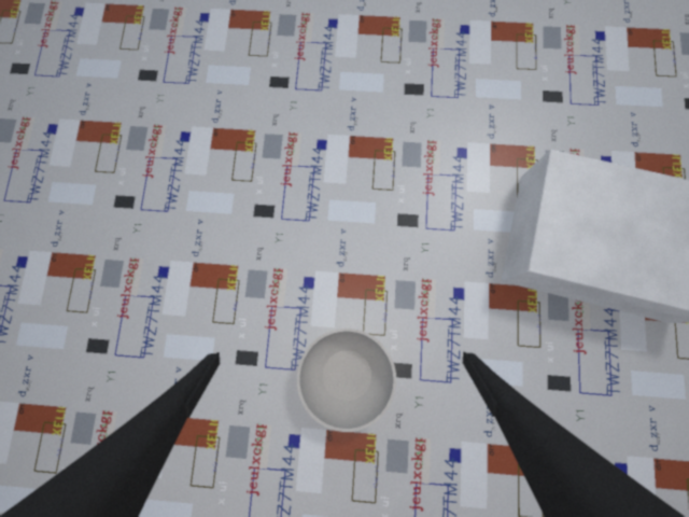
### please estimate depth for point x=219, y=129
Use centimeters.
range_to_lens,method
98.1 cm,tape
That's 98.1 cm.

